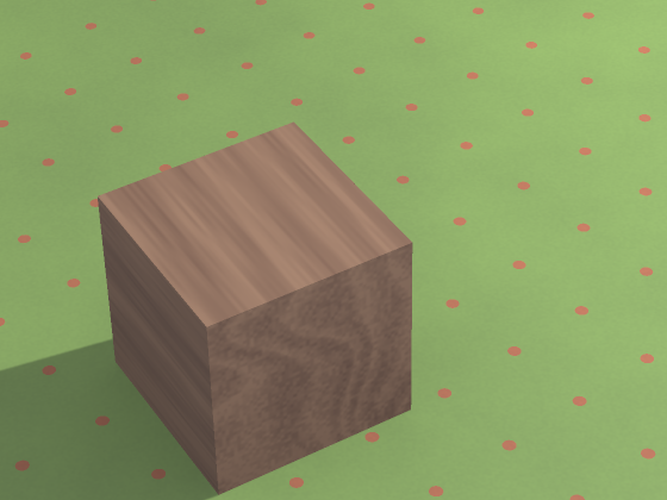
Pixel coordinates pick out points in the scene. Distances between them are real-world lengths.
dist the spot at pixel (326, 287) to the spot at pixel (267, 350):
1.4 centimetres
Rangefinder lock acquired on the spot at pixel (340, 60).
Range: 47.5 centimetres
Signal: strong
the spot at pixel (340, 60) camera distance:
47.5 centimetres
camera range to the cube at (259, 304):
36 centimetres
